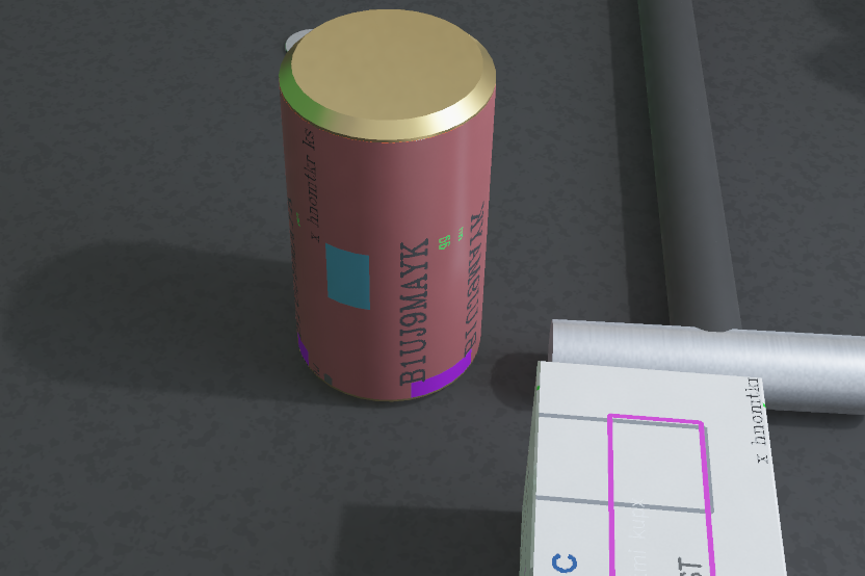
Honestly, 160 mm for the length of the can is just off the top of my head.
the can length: 132 mm.
